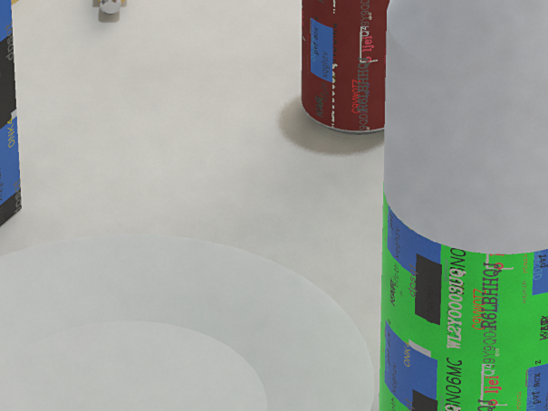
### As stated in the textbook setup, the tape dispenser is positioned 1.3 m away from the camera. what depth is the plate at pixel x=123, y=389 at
1.6 m

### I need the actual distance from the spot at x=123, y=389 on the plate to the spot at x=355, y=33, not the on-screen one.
0.2 m

